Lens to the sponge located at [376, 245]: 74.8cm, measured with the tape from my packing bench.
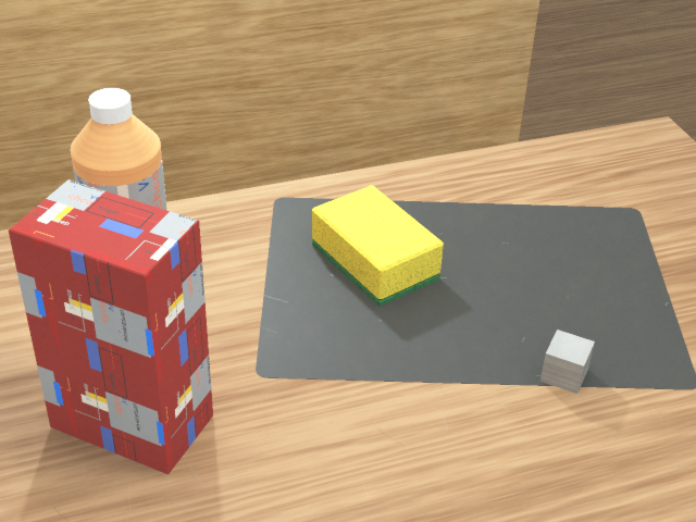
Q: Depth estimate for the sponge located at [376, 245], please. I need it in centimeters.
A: The camera is separated from the sponge located at [376, 245] by 74.8cm.
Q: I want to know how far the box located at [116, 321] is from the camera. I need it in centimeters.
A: The distance from the camera to the box located at [116, 321] is 56.4cm.
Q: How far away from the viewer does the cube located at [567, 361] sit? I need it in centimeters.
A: The camera depth at the cube located at [567, 361] is 67.8cm.
